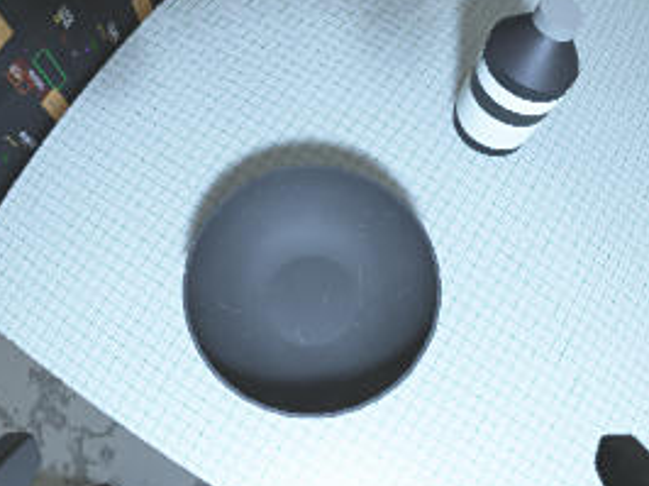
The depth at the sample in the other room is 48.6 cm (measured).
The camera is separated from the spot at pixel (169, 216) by 40.3 cm.
